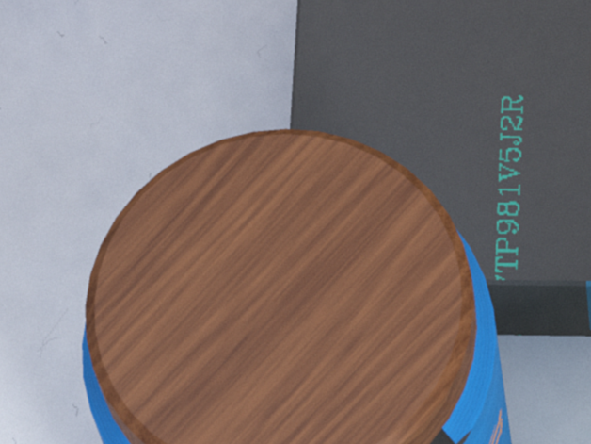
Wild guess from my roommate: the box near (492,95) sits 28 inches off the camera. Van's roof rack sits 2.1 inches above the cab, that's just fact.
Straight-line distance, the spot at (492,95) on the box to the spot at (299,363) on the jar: 5.4 inches.
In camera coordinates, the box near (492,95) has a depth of 35.7 inches.
